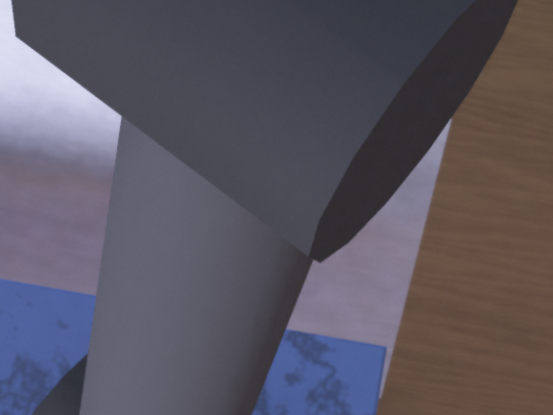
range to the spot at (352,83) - 32 centimeters
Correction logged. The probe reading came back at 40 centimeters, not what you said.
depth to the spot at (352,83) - 40 centimeters
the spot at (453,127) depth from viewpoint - 189 centimeters
